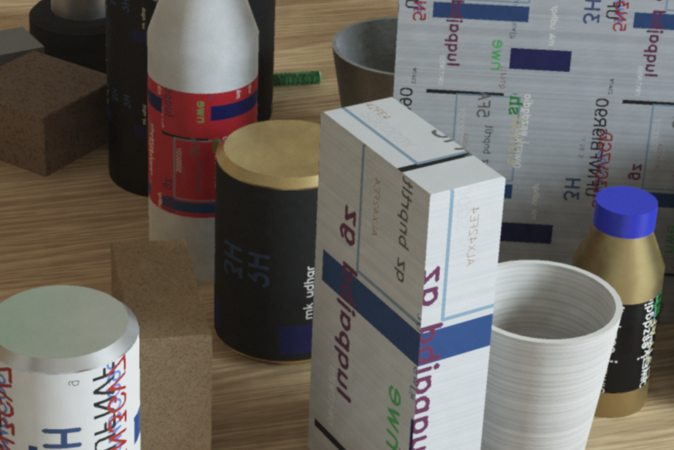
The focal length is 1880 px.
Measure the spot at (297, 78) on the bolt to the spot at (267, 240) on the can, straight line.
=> They're about 350 mm apart.
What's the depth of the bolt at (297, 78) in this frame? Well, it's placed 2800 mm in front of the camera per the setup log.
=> That's 2800 mm.
